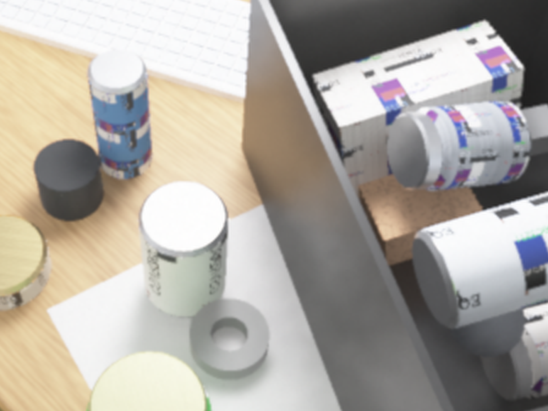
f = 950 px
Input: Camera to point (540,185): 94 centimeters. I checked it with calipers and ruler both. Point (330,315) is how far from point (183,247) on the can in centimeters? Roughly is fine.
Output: 13 centimeters
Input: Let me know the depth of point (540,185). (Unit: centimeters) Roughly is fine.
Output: 94 centimeters
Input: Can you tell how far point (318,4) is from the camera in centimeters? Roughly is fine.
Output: 80 centimeters
